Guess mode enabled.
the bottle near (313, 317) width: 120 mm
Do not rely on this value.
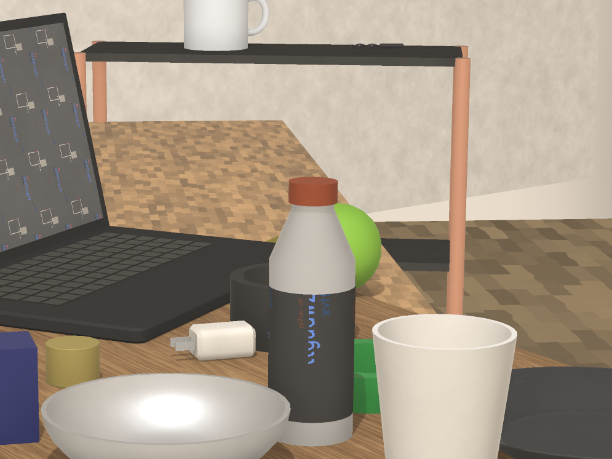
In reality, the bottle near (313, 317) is 52 mm wide.
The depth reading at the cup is 991 mm.
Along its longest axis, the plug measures 62 mm.
